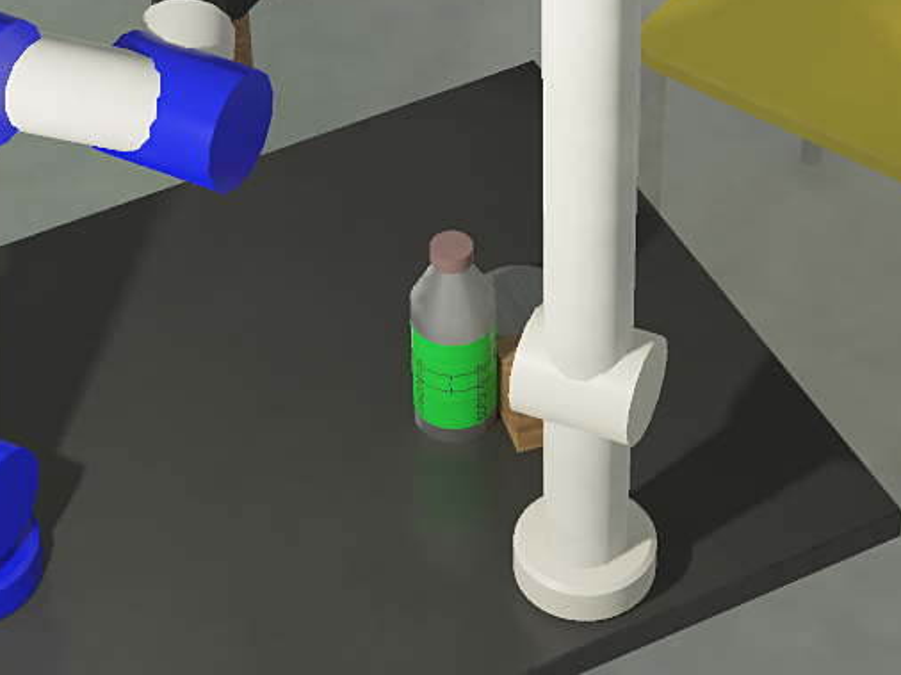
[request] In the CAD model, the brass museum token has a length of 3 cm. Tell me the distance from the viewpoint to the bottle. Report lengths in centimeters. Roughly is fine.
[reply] I'd estimate 214 cm.
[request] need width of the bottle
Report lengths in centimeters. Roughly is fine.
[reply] Close to 6 cm.
